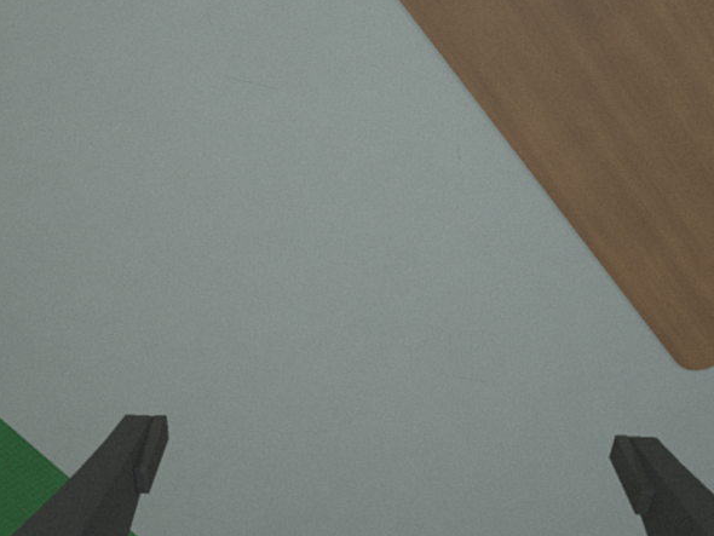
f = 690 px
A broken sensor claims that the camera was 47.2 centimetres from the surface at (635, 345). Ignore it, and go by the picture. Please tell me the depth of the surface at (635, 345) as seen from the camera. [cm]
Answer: 39.8
